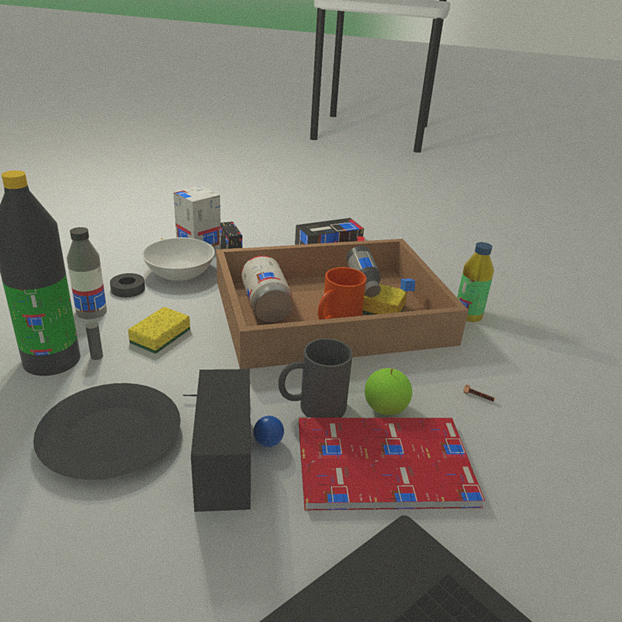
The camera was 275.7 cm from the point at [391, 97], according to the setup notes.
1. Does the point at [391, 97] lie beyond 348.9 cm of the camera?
No.
